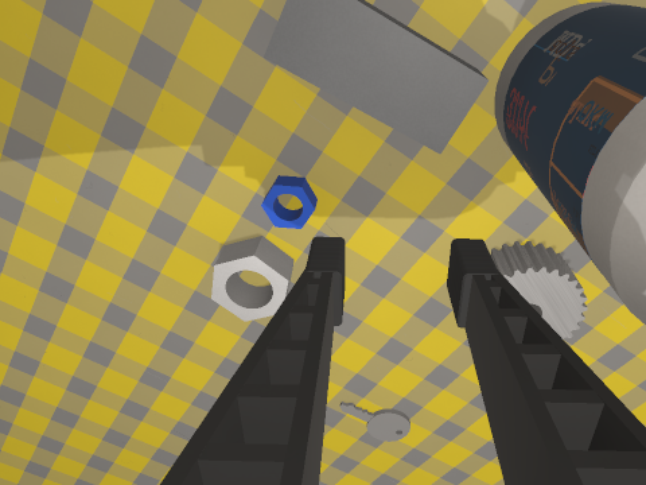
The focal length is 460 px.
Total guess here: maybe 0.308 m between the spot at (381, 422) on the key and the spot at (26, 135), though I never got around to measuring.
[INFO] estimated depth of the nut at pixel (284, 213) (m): 0.199
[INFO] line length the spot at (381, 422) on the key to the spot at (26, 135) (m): 0.222
